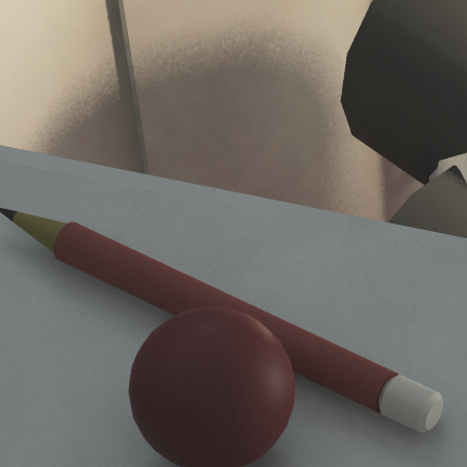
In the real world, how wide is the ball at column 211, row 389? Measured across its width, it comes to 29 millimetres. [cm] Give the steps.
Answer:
True span = 2.9 cm (from the question)
No estimate is needed, so the answer is 2.9 cm.
